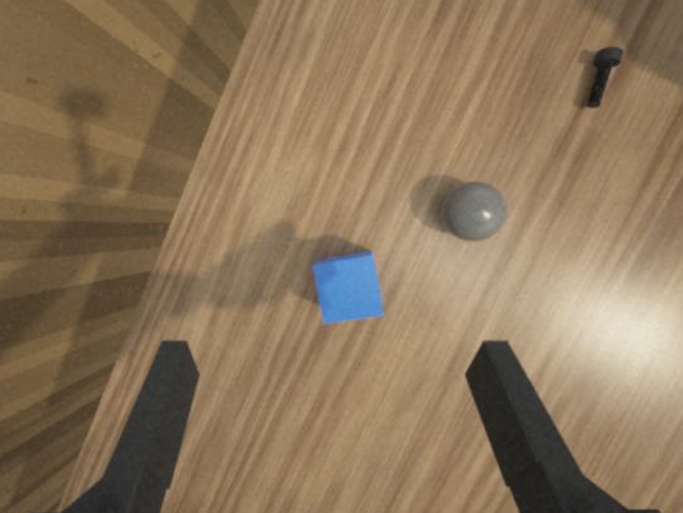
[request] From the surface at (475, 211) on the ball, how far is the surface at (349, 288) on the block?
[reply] ~9.8cm
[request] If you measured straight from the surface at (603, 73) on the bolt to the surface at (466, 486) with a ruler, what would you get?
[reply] ~32.4cm
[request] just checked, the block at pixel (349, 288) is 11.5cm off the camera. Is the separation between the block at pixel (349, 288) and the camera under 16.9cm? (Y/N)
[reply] Y
